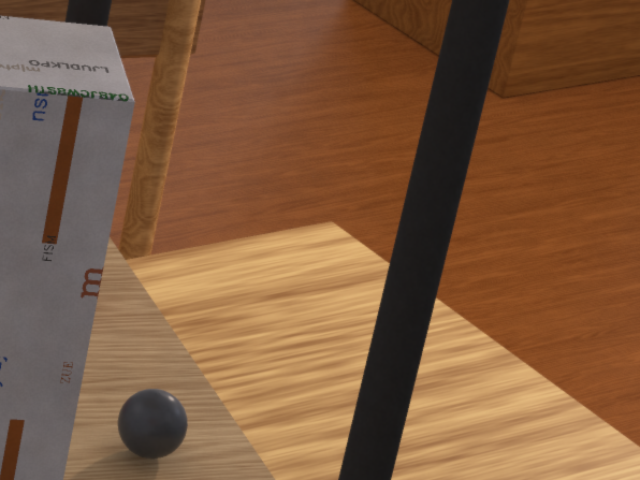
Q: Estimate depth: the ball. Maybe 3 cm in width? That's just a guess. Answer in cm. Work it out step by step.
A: True size ≈ 2.5 cm
Opposite edges: (128, 399), (176, 447)
Size in pixels = √((176 − 128)² + (447 − 399)²) = 68 px
Focal length ≈ 3240 px
Depth = focal length × true size ÷ size in pixels = 3240 × 2.5 ÷ 68 = 119.1 cm
